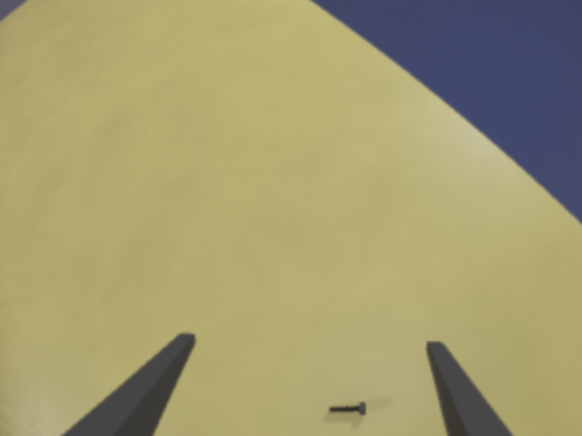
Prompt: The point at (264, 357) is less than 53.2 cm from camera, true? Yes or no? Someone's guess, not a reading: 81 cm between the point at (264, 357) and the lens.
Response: Yes.

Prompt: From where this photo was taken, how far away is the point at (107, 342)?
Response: 26 cm.

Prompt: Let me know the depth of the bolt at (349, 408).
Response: 20.4 cm.

